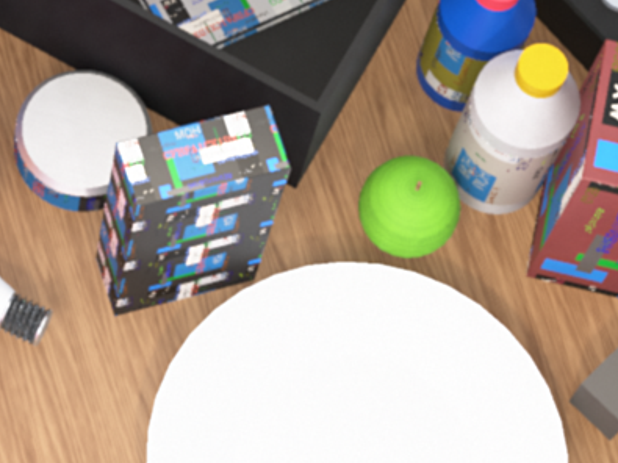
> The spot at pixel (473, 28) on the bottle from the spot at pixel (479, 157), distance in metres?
0.08
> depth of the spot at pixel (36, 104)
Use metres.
1.83
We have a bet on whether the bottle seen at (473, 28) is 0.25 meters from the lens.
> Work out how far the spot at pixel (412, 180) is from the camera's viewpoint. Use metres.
1.82
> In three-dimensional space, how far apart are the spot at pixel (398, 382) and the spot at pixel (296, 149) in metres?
0.16
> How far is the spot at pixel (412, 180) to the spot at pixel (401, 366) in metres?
0.12
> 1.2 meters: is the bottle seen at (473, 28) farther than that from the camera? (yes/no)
Yes
